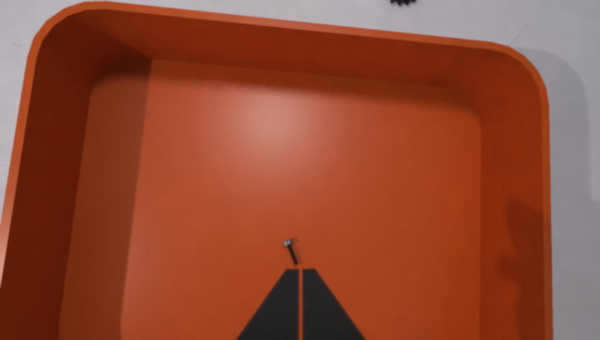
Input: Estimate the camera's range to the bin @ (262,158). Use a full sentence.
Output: Relative to the camera, the bin @ (262,158) sits at a depth of 280 millimetres.
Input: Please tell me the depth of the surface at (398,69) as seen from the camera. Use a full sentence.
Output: The camera depth at the surface at (398,69) is 271 millimetres.
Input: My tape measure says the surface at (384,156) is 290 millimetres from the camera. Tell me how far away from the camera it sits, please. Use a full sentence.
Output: The surface at (384,156) has a depth from the camera of 290 millimetres.
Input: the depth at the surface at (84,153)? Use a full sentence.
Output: Seen from the camera, the surface at (84,153) lies at a depth of 271 millimetres.
